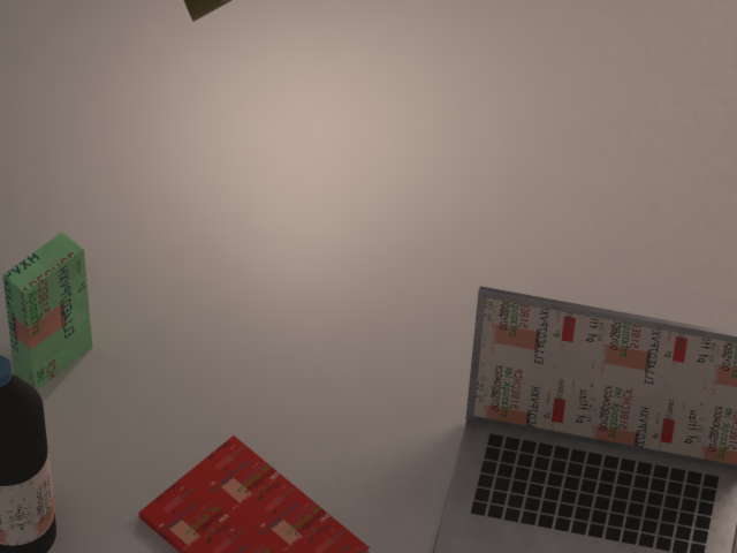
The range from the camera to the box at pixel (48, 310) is 3.86 meters.
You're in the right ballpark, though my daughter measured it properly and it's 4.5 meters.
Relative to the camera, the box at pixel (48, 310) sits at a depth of 4.5 meters.
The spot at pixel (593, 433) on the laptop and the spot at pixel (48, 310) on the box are 0.73 meters apart.
